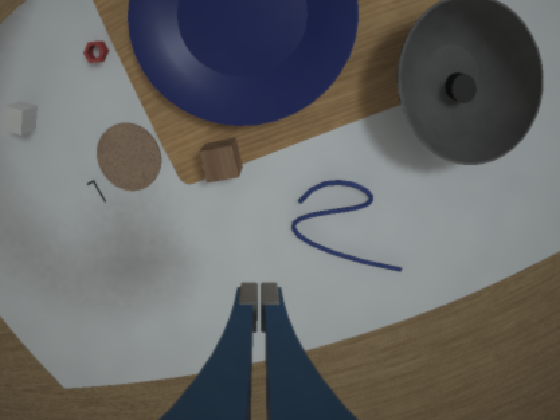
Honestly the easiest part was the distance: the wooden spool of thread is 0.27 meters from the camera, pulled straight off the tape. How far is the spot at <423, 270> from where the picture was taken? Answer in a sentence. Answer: Seen from the camera, the spot at <423, 270> lies at a depth of 0.486 meters.
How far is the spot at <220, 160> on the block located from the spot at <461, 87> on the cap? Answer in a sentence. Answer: The vector from the spot at <220, 160> on the block to the spot at <461, 87> on the cap has a length of 0.279 meters.
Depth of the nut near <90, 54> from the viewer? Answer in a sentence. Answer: The range from the camera to the nut near <90, 54> is 0.359 meters.
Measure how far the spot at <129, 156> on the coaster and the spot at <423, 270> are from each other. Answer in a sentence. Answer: The Euclidean distance from the spot at <129, 156> on the coaster to the spot at <423, 270> measures 0.424 meters.
